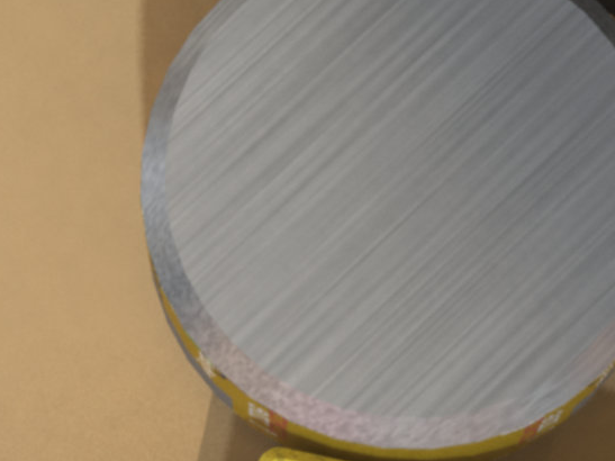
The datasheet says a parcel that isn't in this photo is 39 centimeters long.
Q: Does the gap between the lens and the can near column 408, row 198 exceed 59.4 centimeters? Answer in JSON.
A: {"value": false}
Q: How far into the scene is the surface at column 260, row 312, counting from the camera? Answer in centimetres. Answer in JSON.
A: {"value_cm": 45.2}
